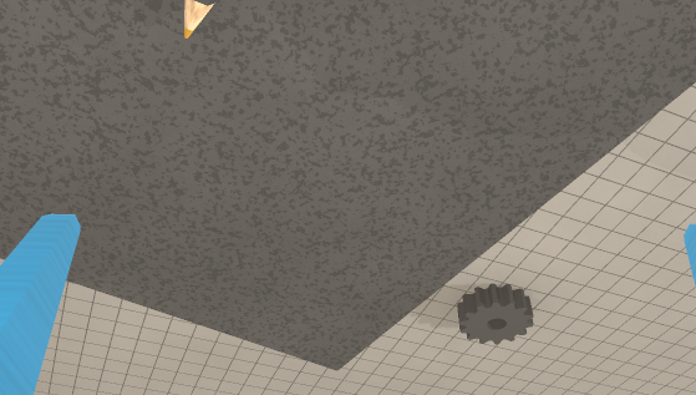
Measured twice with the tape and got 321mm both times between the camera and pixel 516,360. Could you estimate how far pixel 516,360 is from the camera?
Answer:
321mm
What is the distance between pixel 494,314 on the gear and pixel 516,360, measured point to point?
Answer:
57mm
